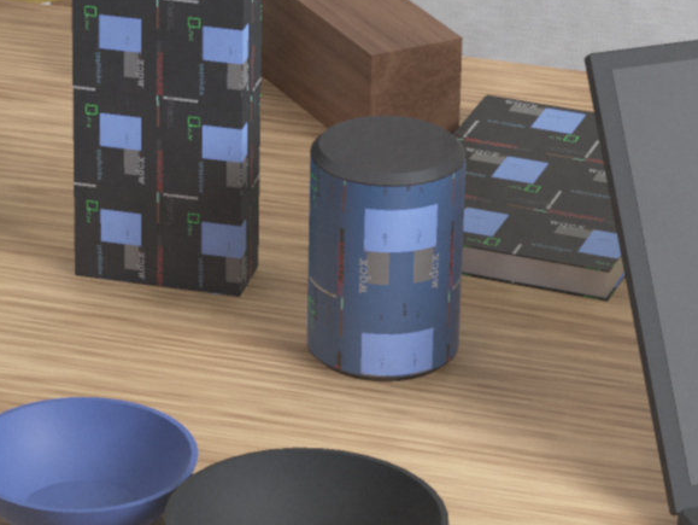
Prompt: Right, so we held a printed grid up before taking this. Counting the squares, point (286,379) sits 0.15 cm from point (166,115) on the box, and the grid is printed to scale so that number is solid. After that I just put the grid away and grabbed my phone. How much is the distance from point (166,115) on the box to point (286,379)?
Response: That 0.15 cm doesn't fit this picture. I'd estimate 0.15 meters.

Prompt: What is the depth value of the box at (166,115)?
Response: roughly 1.86 meters

